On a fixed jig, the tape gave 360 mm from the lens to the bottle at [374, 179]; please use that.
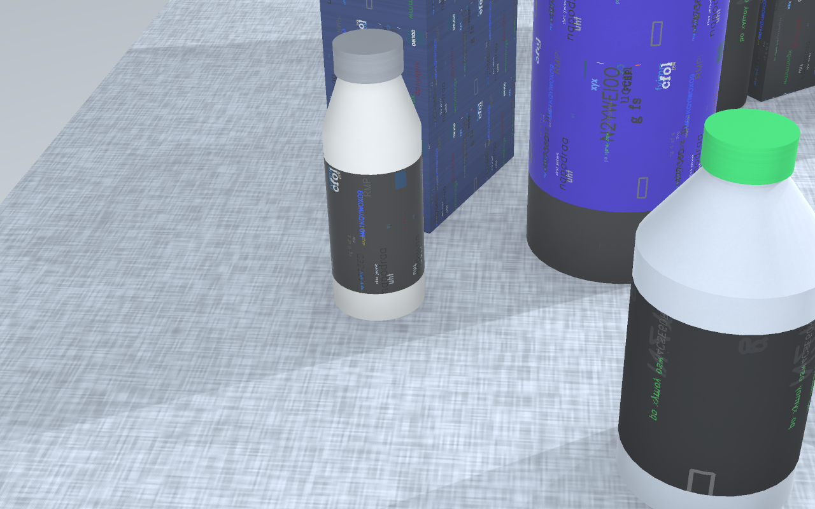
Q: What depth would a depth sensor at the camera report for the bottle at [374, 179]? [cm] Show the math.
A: Distance from the camera = 36.0 cm (your figure)
Answer: 36.0 cm
